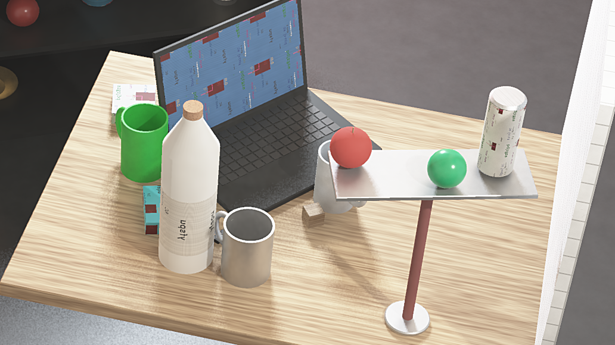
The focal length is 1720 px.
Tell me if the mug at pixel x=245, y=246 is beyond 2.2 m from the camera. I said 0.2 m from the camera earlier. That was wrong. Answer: yes
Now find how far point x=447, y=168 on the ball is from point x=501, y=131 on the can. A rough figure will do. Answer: 0.1 m
